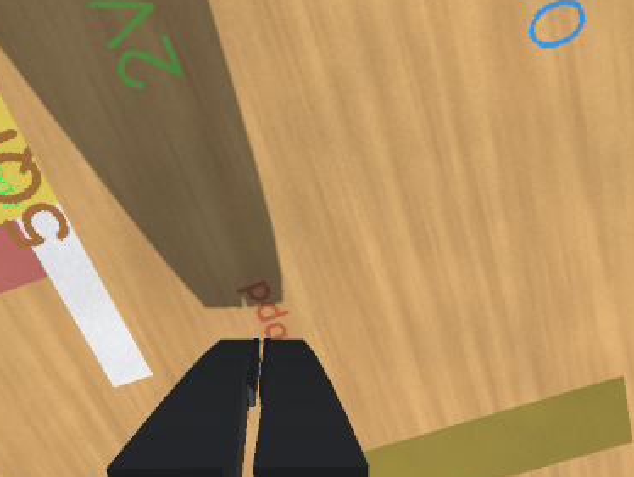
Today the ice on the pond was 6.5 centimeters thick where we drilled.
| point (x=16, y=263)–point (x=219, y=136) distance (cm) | 5.7 |
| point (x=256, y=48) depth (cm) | 11.1 |
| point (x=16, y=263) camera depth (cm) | 12.5 |
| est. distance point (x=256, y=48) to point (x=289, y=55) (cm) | 0.7 |
